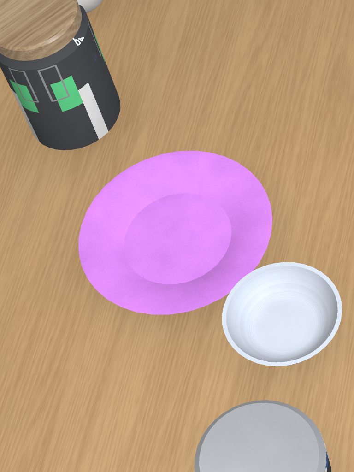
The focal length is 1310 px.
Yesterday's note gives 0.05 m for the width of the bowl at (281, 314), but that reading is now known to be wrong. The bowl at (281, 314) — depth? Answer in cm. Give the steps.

Actual size ≈ 8.3 cm
Opposite edges: (222, 314), (341, 314)
Size in pixels = 341 - 222 = 119 px
Depth = focal length · actual size / size in pixels = 1310 · 8.3 / 119 = 91.4 cm
